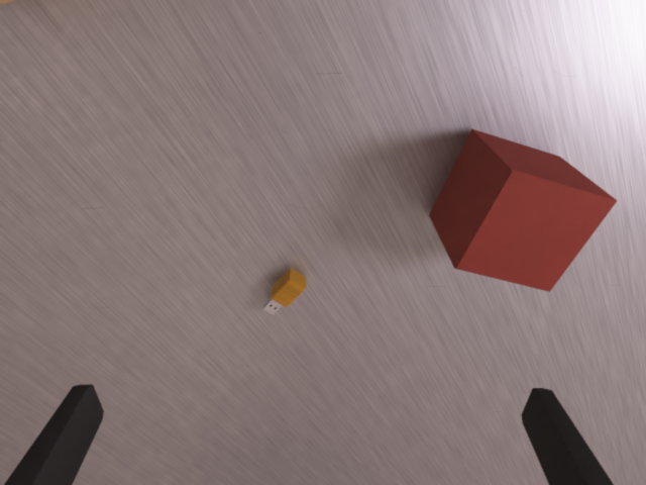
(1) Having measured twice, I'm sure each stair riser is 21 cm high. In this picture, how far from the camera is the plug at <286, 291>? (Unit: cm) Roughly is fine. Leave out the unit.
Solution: 27
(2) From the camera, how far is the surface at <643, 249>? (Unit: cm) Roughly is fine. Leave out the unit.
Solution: 28
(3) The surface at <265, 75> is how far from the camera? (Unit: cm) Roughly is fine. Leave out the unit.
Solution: 21
